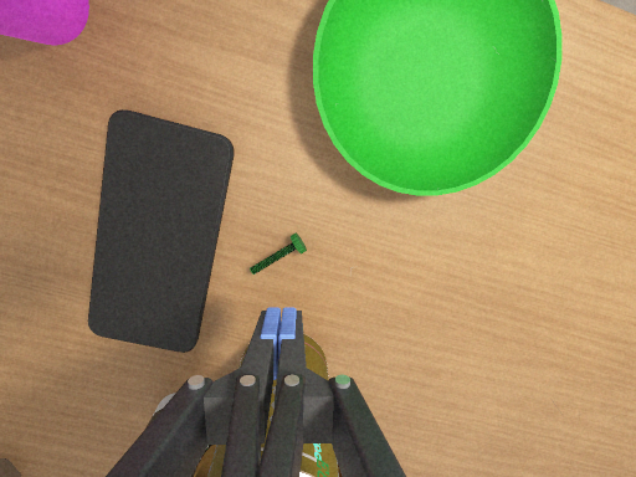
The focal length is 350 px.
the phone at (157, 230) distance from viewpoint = 231 mm.
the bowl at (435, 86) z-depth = 218 mm.
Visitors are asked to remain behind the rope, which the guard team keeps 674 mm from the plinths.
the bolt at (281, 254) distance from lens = 238 mm.
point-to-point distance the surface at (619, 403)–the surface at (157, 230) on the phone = 390 mm.
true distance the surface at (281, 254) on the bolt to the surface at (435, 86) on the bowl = 145 mm.
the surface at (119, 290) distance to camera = 241 mm.
